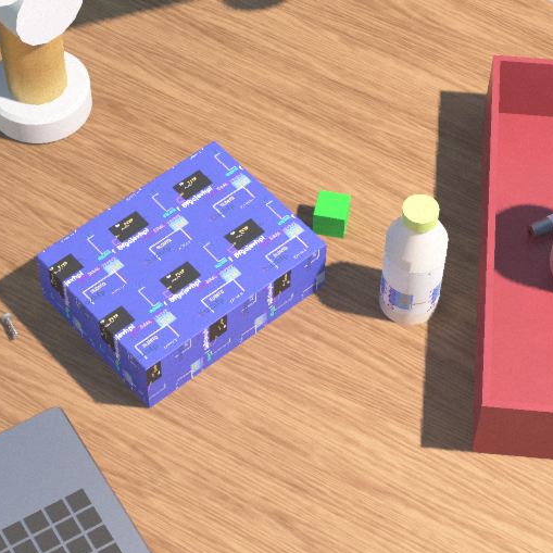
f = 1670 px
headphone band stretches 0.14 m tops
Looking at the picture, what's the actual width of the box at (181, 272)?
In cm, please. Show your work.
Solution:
Distance ~ 145.3 cm
Edges: (84, 338), (278, 200)
Span in pixels = sqrt((278 - 84)**2 + (338 - 200)**2) = 238 px
Real span = distance * span in pixels / focal length = 145.3 * 238 / 1670 = 20.7 cm
